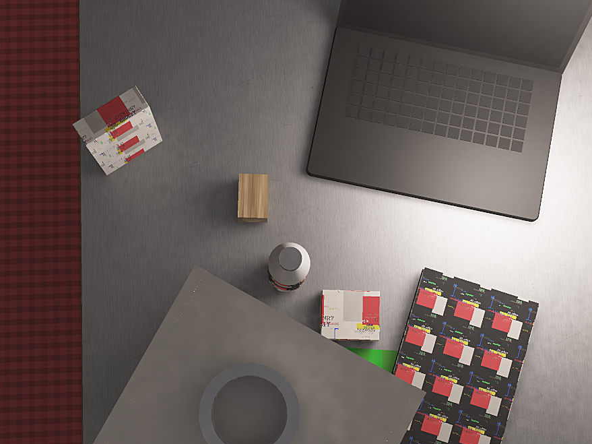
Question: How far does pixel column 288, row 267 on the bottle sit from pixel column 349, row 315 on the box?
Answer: 16.5 centimeters.

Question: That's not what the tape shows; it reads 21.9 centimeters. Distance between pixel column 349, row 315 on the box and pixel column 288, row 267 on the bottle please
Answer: 21.9 centimeters.

